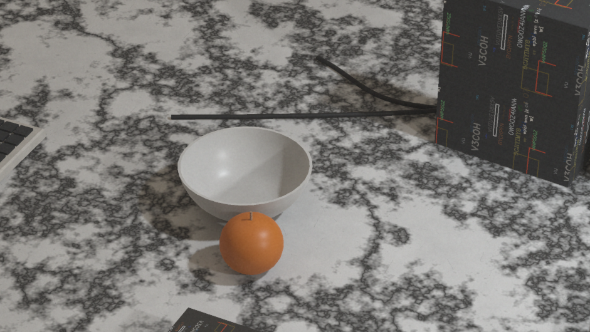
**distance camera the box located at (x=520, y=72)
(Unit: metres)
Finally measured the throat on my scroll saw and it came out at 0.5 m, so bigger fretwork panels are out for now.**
1.7 m

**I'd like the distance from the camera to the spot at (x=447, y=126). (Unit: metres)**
1.8 m

